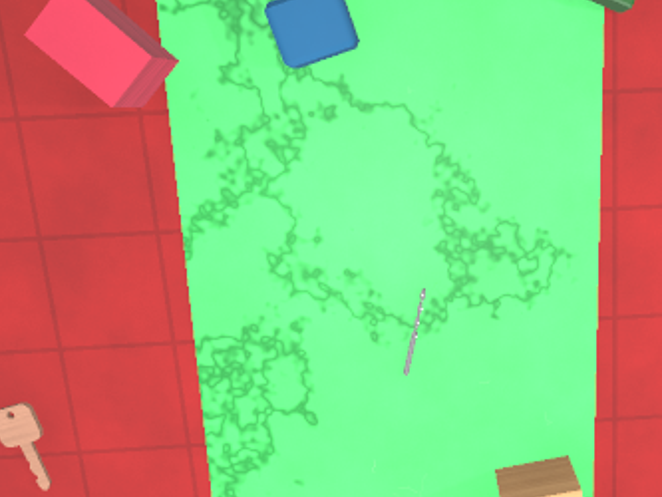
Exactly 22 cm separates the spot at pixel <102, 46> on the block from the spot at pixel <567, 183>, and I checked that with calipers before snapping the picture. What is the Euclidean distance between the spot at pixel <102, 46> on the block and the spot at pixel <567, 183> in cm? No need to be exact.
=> 22 cm
